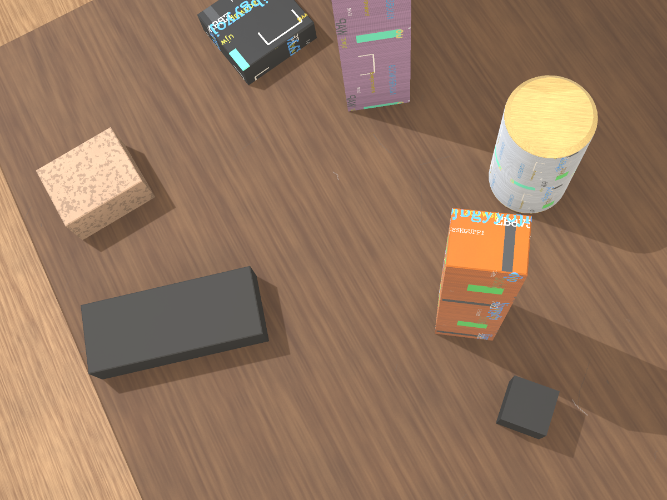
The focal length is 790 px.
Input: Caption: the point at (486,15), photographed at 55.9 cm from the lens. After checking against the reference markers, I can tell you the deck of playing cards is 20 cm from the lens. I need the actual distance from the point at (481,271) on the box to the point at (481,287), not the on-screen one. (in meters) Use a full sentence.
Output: The point at (481,271) on the box and the point at (481,287) are 0.026 m apart.
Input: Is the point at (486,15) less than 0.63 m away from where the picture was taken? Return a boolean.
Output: True
